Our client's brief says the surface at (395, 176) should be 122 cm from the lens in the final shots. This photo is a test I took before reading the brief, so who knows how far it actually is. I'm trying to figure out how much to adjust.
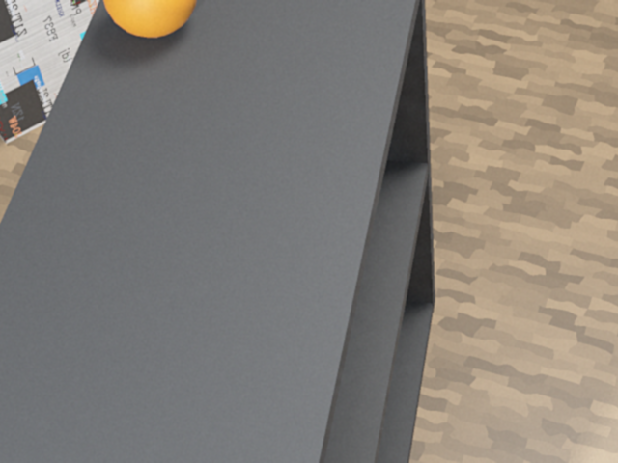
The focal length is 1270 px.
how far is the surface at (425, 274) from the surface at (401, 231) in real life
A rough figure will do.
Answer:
17 cm
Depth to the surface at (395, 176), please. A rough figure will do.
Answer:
105 cm
